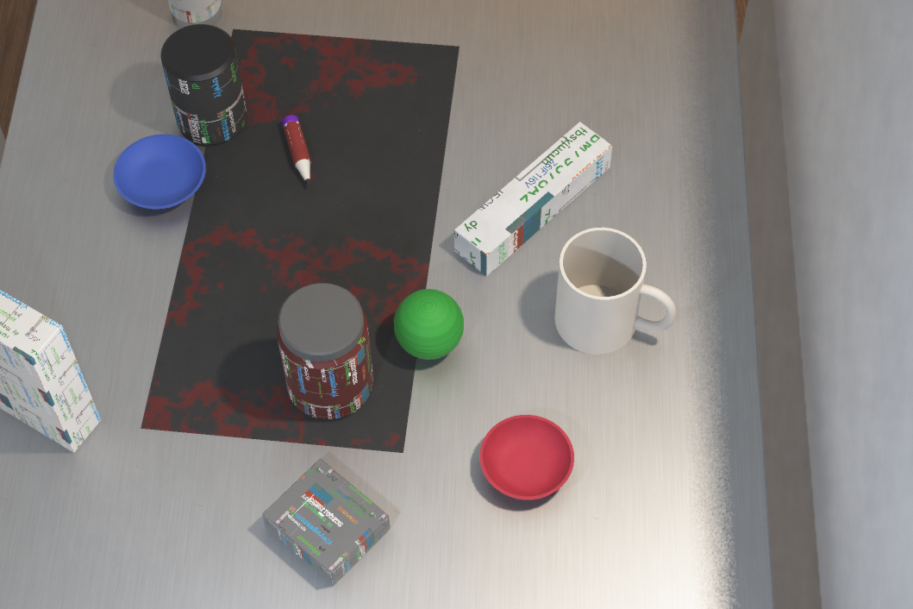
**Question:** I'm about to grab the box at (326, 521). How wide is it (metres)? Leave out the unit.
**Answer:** 0.09

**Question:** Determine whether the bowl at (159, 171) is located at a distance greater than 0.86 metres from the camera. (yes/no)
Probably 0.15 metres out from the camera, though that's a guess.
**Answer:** Yes

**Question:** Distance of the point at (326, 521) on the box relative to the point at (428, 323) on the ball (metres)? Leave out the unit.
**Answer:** 0.21

